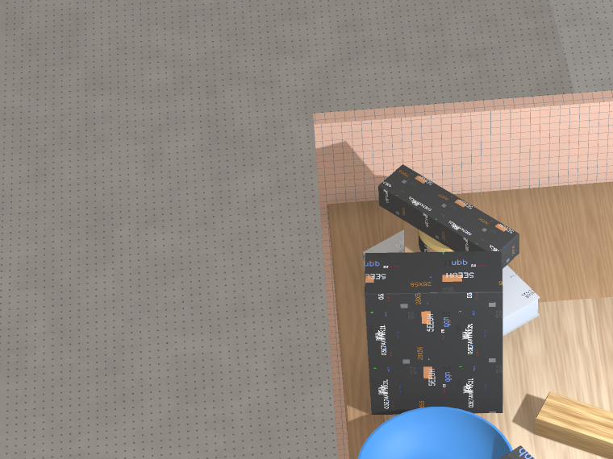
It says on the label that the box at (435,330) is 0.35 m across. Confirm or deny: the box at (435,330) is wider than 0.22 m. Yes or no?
yes
